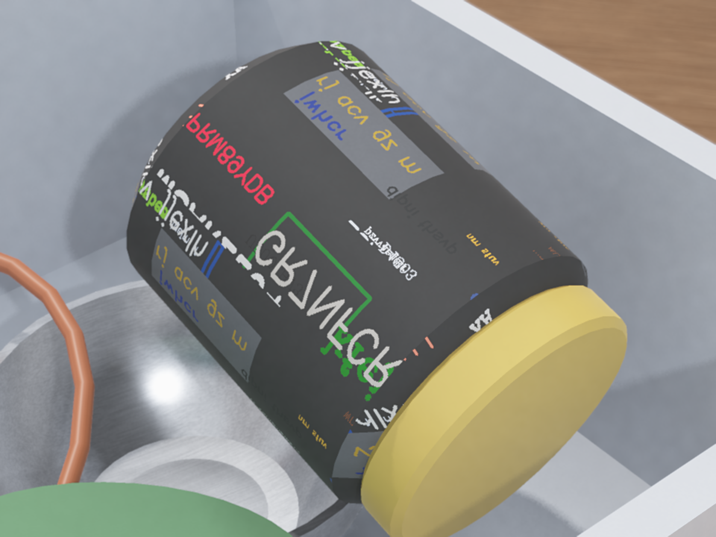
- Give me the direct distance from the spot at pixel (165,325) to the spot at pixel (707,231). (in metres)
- 0.171 meters.
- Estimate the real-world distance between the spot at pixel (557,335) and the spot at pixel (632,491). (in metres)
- 0.137 meters.
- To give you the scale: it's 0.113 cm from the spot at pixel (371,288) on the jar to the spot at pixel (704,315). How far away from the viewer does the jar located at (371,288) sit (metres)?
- 0.418 meters.
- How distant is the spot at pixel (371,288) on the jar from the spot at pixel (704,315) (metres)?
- I think there's been a mix-up: it looks like 0.113 meters, not 0.113 cm.
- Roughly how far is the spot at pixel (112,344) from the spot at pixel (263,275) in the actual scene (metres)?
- 0.126 meters.
